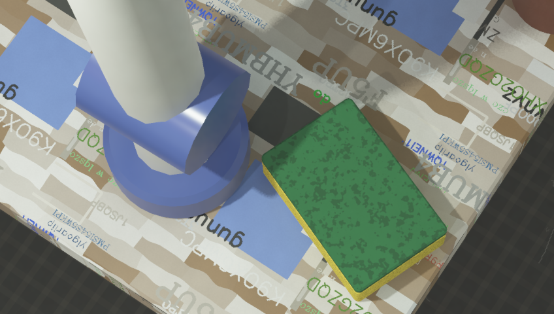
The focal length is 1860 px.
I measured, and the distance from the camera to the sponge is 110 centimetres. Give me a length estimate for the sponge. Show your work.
Depth ≈ 110.0 cm (from the question)
Opposite edges: (303, 127), (404, 269)
Size in the image = √((404 − 303)² + (269 − 127)²) = 174 px
True size = depth × size in the image / focal length = 110.0 × 174 / 1860 = 10.3 cm
